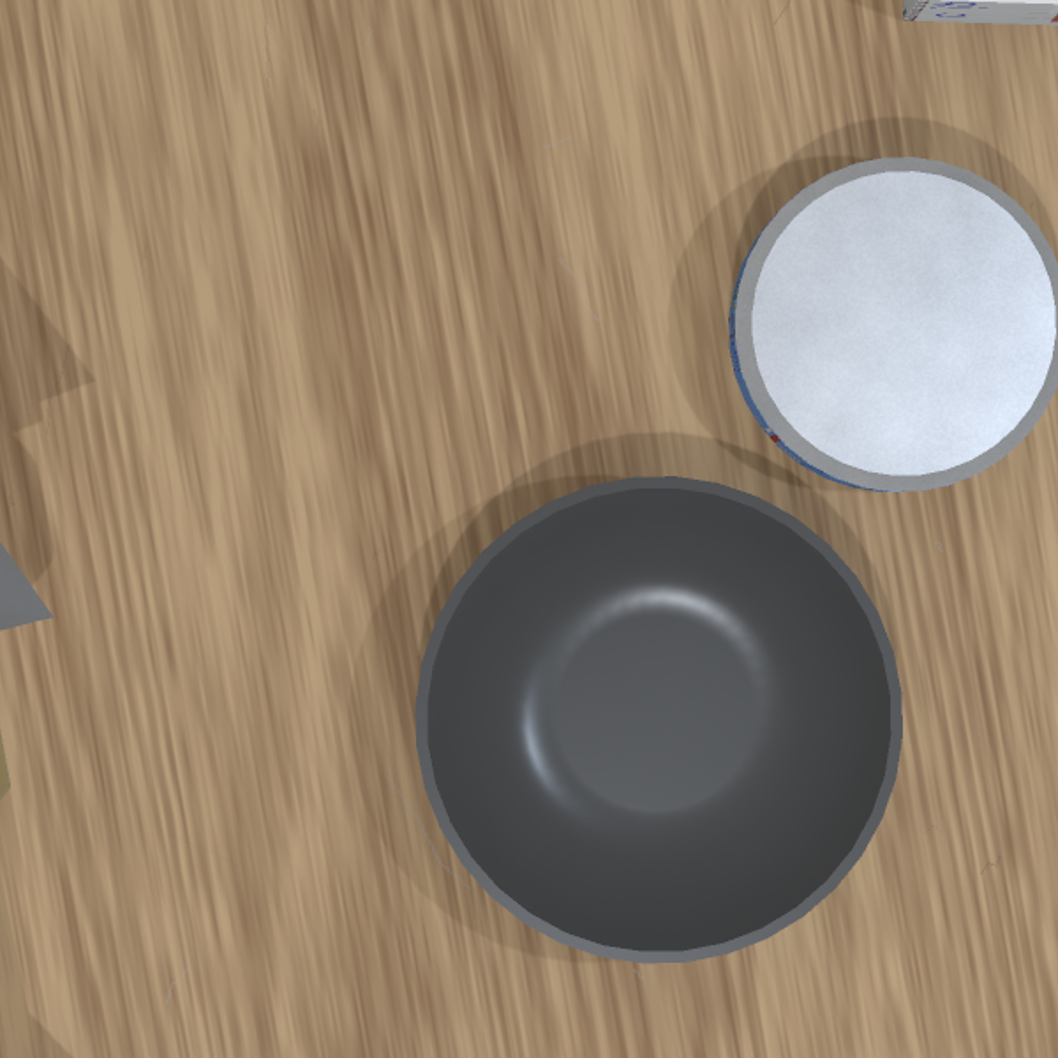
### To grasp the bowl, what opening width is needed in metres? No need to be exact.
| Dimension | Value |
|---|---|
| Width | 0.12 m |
0.12 m

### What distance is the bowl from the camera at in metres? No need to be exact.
~0.85 m

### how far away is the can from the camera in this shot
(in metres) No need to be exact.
~0.82 m

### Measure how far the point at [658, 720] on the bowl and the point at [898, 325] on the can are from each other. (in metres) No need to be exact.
~0.12 m

